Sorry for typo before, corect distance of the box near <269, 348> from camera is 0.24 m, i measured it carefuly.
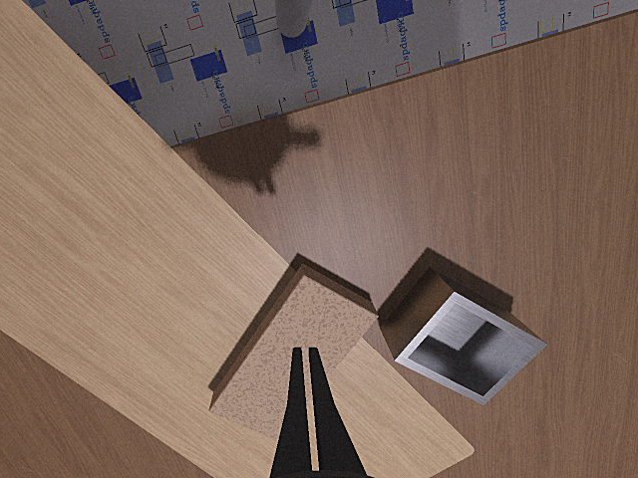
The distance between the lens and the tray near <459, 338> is 0.28 m.
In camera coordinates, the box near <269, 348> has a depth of 0.24 m.
